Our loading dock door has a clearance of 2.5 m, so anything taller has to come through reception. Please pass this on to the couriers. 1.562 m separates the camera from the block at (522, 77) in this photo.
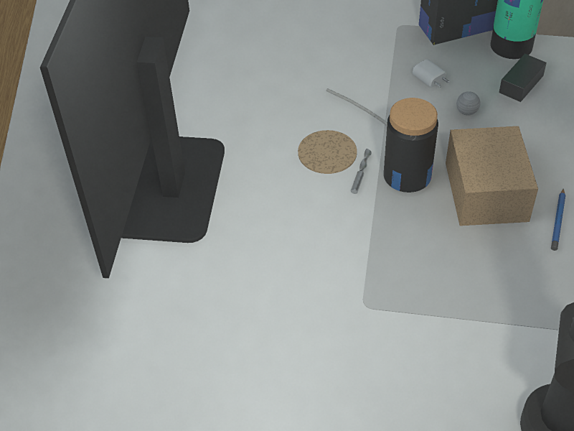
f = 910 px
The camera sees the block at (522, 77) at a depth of 1.562 m.
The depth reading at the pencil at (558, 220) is 1.38 m.
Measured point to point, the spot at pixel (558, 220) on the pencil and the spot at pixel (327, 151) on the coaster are 0.38 m apart.
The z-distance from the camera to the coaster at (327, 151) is 1.499 m.
